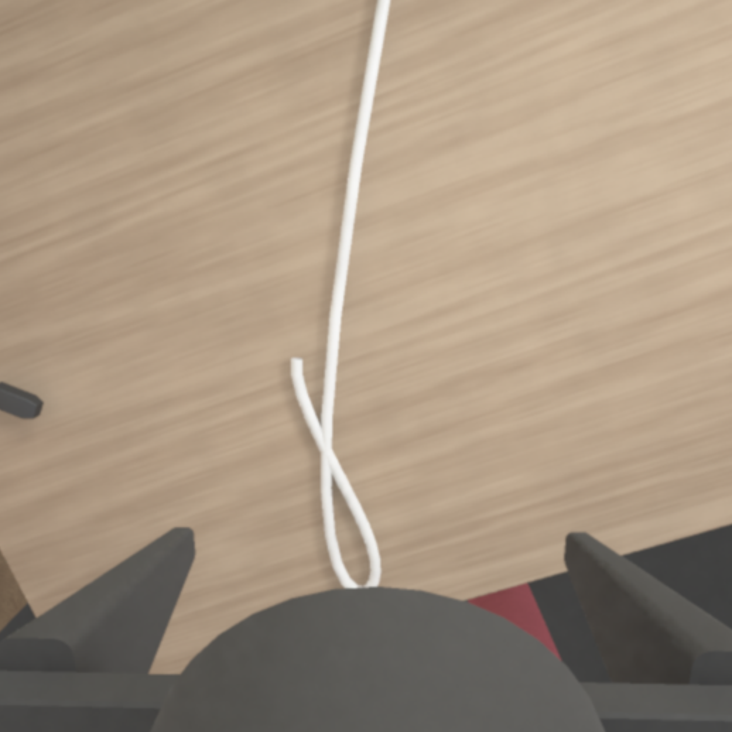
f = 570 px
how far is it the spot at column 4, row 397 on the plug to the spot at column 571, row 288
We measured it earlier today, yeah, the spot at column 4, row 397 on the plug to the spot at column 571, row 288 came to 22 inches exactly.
22 inches.

